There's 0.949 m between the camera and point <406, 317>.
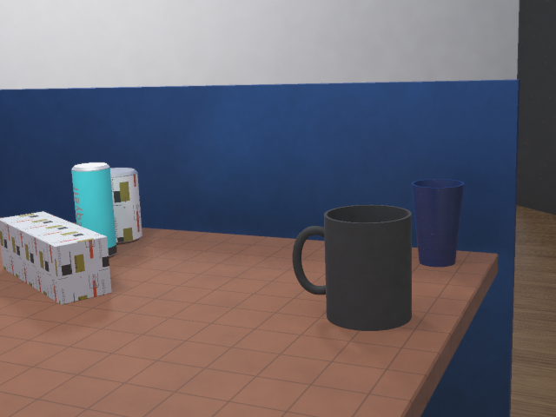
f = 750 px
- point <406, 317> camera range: 0.949 m.
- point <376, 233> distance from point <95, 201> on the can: 0.574 m.
